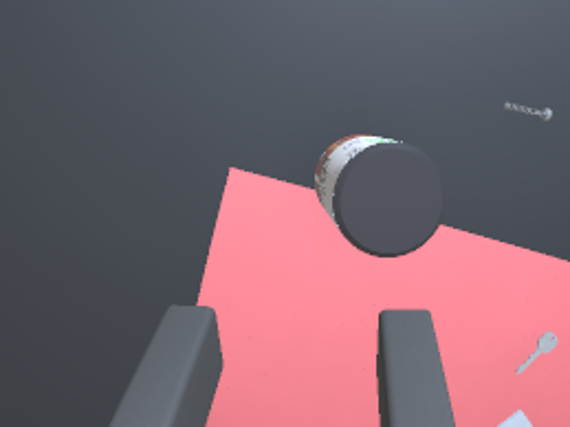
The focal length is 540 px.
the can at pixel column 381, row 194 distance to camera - 32.4 centimeters.
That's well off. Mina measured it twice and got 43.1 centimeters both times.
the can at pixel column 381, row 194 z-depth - 43.1 centimeters.
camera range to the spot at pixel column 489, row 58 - 55.8 centimeters.
